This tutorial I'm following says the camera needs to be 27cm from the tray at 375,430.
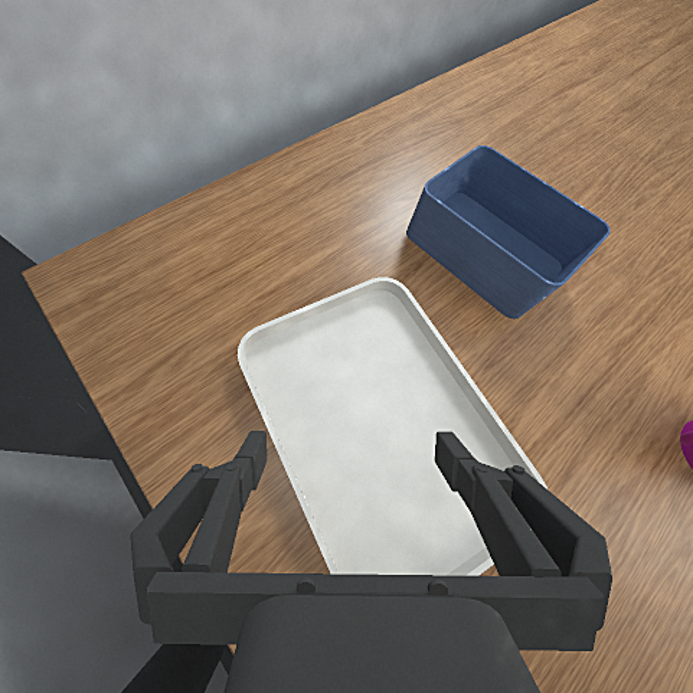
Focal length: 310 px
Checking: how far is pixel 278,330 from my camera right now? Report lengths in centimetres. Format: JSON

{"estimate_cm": 35}

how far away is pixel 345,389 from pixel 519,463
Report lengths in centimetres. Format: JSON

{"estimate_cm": 18}

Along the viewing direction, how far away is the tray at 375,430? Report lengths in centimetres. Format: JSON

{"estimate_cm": 32}

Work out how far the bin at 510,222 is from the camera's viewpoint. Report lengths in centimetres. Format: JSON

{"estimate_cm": 45}

